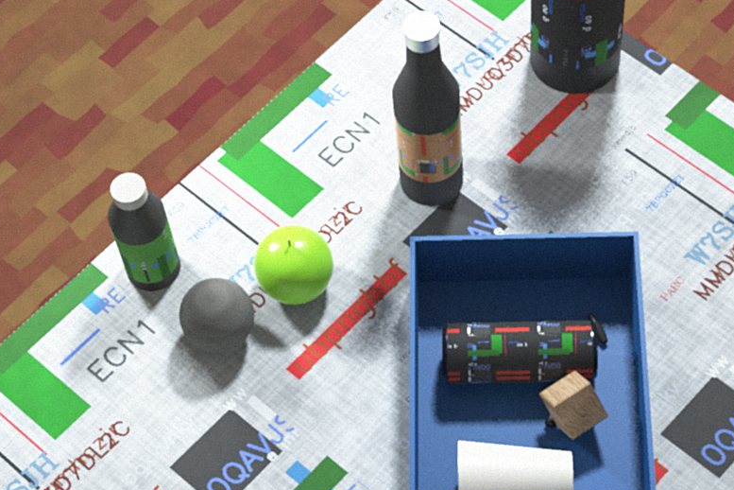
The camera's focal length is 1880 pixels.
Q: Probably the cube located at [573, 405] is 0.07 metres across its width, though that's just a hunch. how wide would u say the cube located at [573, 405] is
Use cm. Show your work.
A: Depth ~ 158.3 cm
Edge pixels: (553, 418), (595, 391)
Size in the image = sqrt((595 - 553)**2 + (418 - 391)**2) = 50 px
Physical size = depth * size in the image / focal length = 158.3 * 50 / 1880 = 4.2 cm
